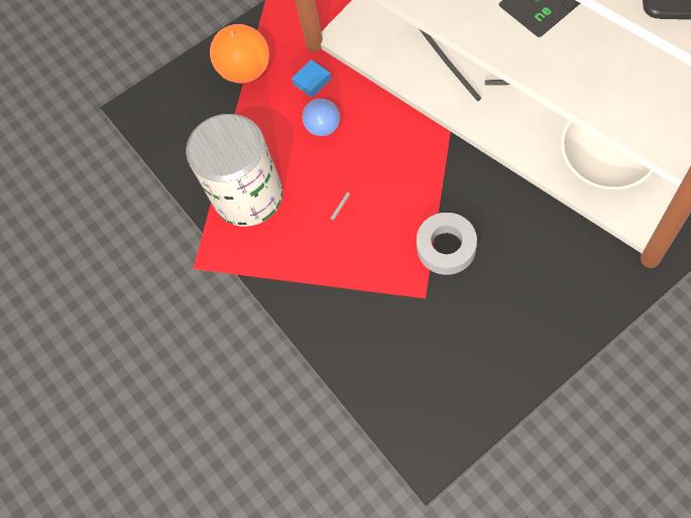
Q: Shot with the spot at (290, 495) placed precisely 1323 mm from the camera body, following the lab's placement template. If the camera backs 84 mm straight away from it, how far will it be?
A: 1407 mm.
